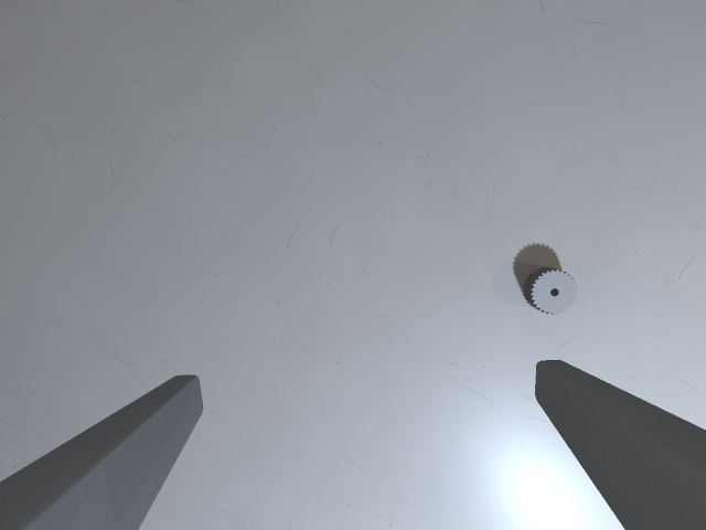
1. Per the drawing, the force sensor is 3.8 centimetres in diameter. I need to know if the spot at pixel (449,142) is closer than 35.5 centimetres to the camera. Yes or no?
yes
